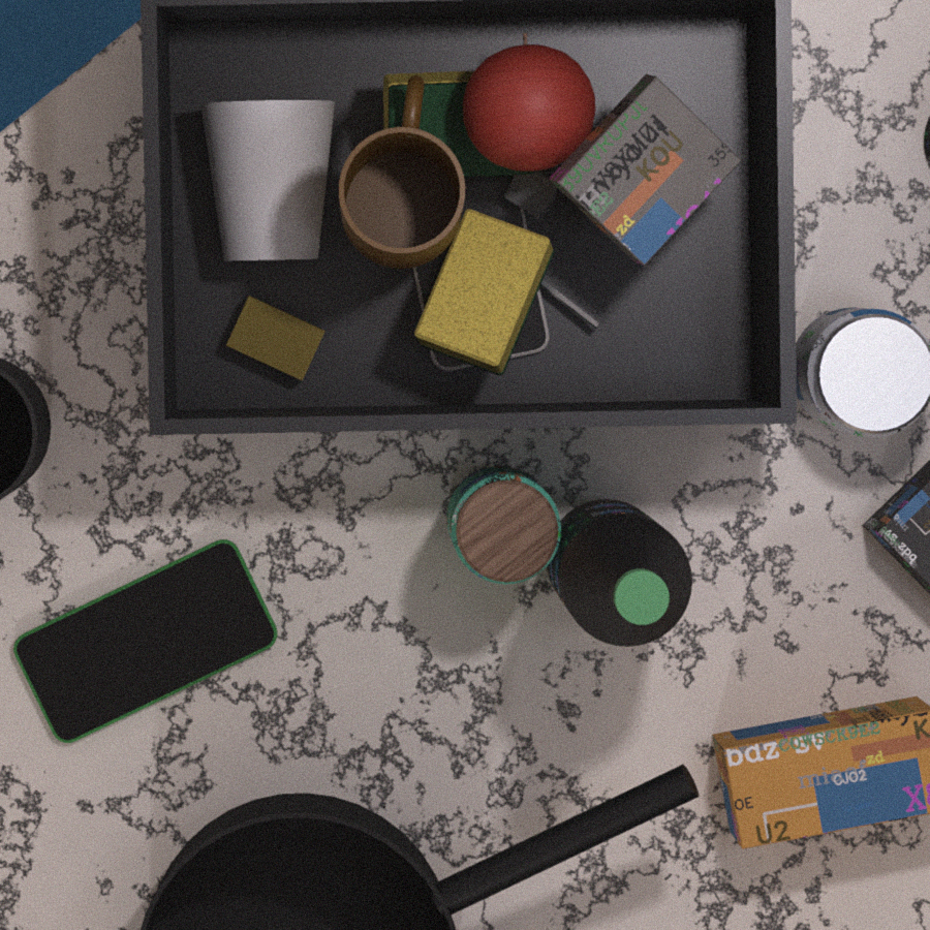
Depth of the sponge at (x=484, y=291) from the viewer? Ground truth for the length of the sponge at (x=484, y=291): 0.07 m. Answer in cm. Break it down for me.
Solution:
Physical size ≈ 7.0 cm (given)
Endpoints: (456, 358), (512, 225)
Apparent size = √((512 − 456)² + (358 − 225)²) = 144 px
Focal length ≈ 3960 px
Depth = focal length × physical size ÷ apparent size = 3960 × 7.0 ÷ 144 = 192.5 cm
